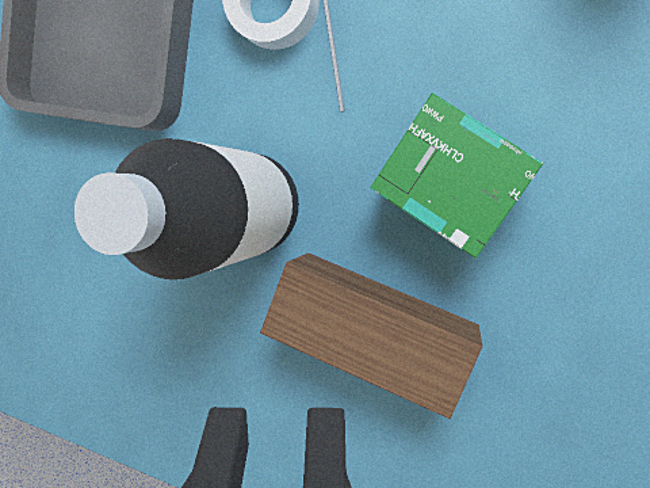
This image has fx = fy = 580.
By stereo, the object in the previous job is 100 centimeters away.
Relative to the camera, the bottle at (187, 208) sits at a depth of 23.1 centimeters.
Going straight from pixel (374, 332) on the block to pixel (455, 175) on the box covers 8.9 centimeters.
